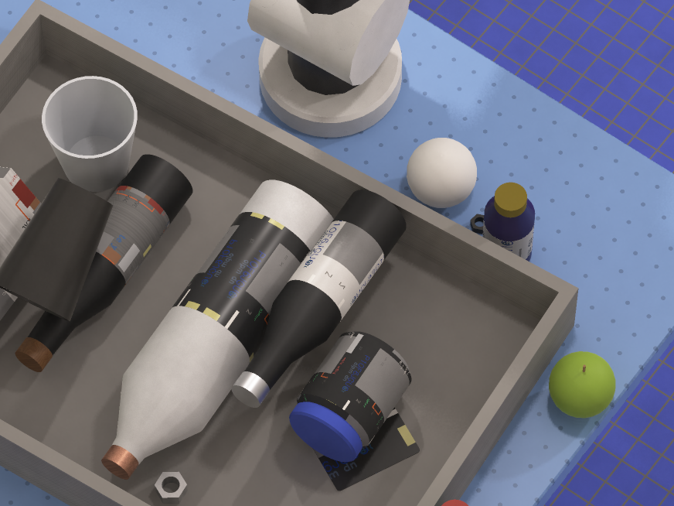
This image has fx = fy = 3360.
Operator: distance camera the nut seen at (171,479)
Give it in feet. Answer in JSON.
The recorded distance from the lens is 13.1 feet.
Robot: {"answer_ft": 13.1}
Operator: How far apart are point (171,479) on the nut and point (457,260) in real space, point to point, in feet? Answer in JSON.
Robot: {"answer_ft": 1.5}
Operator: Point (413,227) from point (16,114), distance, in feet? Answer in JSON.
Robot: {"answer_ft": 1.8}
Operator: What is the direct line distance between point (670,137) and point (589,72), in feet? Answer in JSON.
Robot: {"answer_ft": 0.6}
